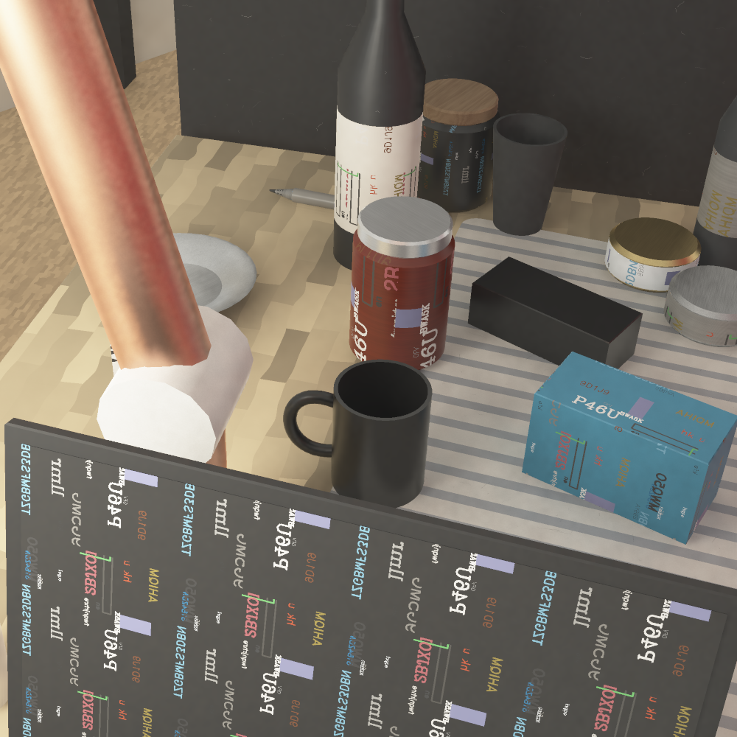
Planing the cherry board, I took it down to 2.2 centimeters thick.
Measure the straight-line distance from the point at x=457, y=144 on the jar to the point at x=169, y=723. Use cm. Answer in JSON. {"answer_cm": 69.5}
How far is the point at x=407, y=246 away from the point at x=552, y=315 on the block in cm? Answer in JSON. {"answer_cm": 15.2}
